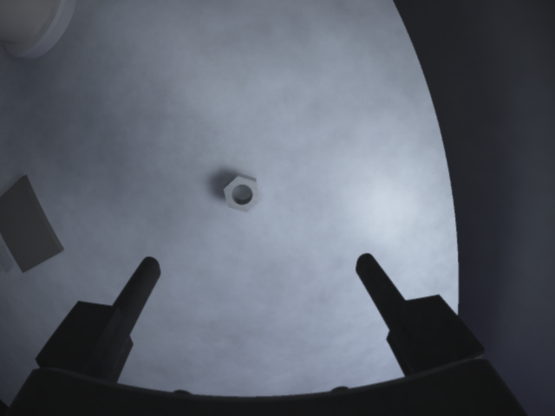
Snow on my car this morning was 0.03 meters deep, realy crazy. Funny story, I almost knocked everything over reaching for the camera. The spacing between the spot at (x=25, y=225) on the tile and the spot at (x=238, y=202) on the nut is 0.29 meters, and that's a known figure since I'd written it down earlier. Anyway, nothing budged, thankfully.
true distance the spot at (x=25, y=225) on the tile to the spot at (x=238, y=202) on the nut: 0.29 meters
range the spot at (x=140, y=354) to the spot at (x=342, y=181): 0.38 meters
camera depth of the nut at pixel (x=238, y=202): 0.26 meters
